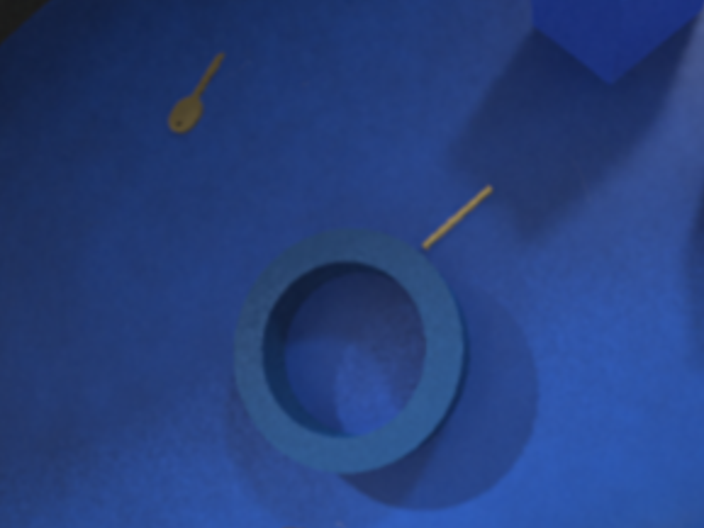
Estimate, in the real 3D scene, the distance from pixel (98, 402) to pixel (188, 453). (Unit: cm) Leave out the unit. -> 7.5
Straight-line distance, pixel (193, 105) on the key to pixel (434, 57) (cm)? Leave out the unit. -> 14.6
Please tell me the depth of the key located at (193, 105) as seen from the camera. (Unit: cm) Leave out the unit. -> 32.3
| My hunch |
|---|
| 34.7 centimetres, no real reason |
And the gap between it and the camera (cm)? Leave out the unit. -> 32.3
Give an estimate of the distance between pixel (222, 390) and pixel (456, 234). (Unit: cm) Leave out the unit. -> 14.1
